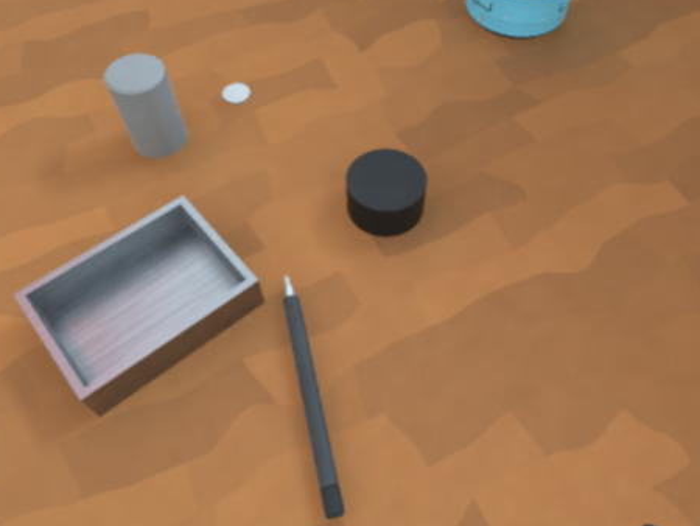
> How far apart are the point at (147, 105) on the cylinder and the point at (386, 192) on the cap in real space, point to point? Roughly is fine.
14 cm.
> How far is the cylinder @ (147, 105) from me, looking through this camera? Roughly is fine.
34 cm.
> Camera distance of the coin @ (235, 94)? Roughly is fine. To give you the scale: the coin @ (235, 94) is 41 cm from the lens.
41 cm.
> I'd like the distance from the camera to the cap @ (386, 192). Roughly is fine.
33 cm.
